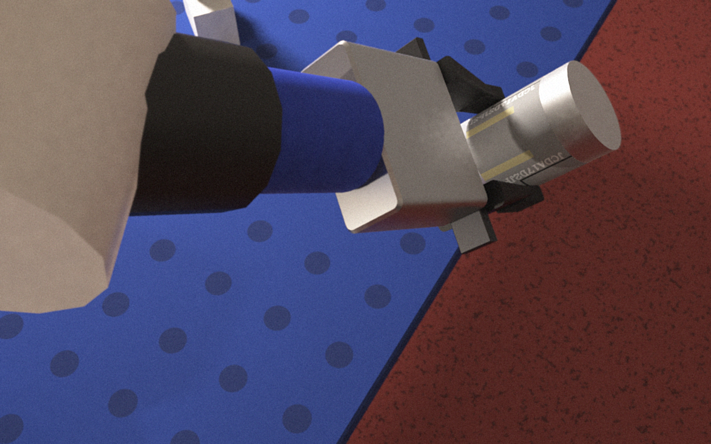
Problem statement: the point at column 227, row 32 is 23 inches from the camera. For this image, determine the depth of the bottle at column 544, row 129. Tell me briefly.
The camera is 12.1 inches from the bottle at column 544, row 129.

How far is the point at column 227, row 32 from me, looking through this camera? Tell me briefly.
No need to estimate: it's 23 inches.

